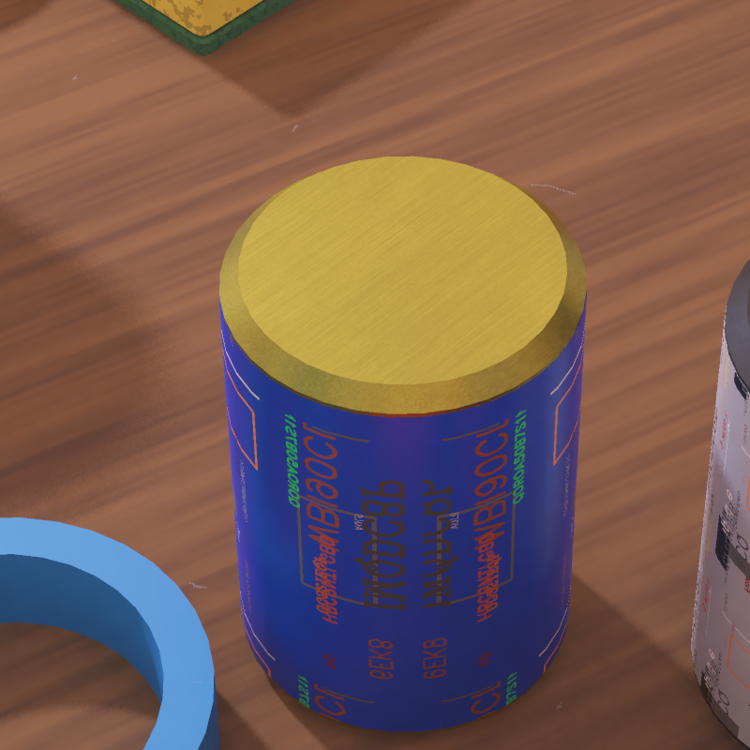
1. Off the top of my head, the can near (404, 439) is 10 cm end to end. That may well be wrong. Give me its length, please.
about 12.6 cm
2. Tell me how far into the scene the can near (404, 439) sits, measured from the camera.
about 56.6 cm
